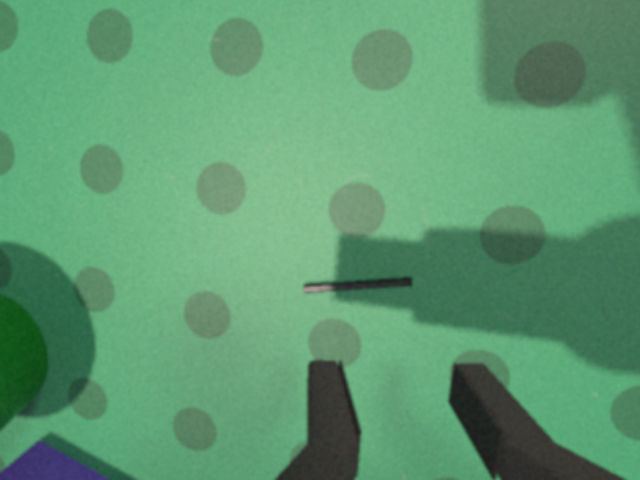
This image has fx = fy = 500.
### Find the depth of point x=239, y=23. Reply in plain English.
It's roughly 6.4 in from the lens.

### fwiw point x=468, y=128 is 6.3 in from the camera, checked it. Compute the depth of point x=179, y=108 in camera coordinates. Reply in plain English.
6.7 in from the camera.

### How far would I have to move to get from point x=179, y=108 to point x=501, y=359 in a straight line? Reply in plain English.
I get 5.4 in.

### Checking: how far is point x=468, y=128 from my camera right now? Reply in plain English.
It's 6.3 in.

